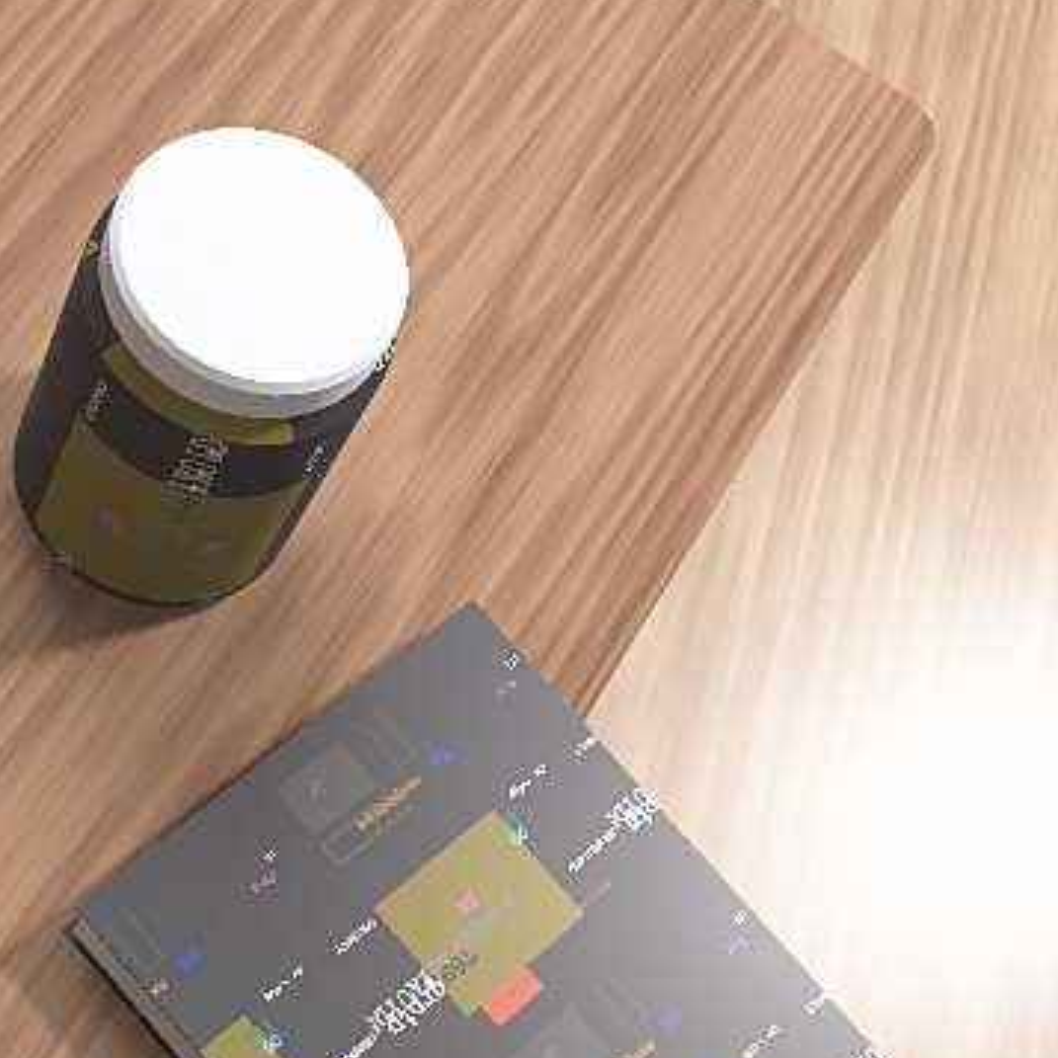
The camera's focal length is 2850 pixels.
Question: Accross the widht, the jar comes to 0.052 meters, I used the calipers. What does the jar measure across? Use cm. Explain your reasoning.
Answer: Actual size ≈ 5.2 cm (as stated)
Answer: 5.2 cm
